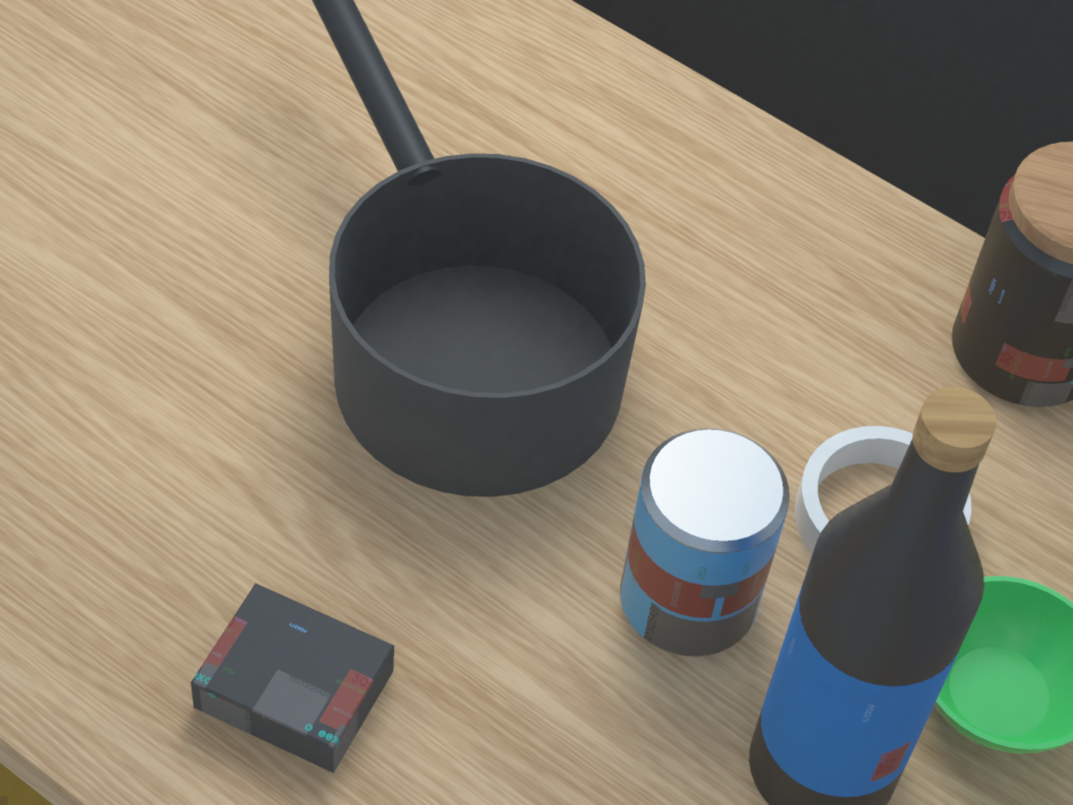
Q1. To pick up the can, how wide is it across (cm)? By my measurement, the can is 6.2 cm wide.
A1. 6.2 cm.

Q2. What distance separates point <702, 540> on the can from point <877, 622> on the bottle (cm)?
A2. Around 11.9 cm.

